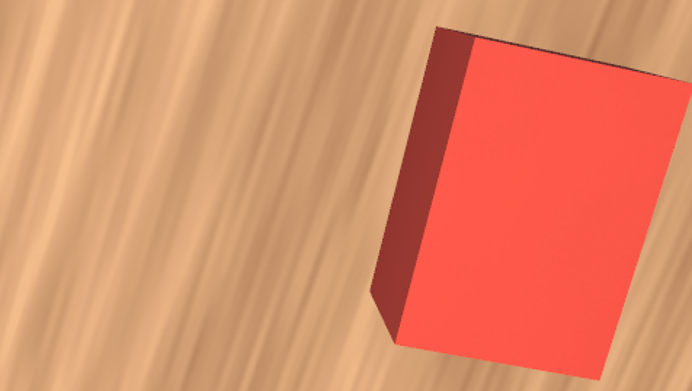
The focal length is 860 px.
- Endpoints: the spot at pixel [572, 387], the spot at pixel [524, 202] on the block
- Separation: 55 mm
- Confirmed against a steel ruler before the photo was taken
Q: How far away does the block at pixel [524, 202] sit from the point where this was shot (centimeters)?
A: About 14 cm.
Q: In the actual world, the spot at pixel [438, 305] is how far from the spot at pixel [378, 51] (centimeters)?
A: About 4.6 cm.
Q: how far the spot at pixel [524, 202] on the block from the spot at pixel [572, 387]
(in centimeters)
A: 5.5 cm.
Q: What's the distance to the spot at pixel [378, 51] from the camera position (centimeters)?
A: About 15.5 cm.
